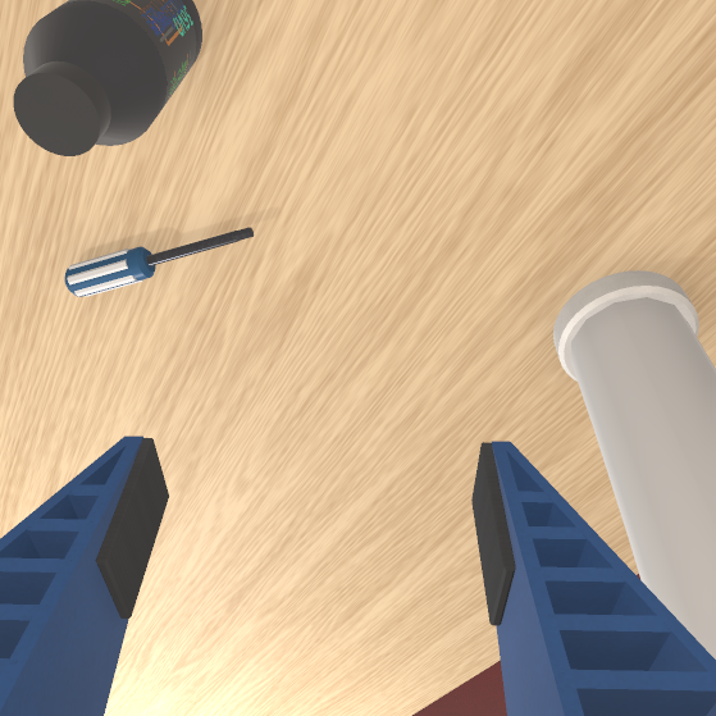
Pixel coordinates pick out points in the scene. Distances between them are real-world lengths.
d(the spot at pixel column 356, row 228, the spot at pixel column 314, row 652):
58 cm
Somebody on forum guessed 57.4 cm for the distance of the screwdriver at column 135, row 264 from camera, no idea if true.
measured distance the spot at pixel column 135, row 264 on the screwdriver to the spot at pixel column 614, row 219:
29.3 cm
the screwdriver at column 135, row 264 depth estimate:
39.4 cm
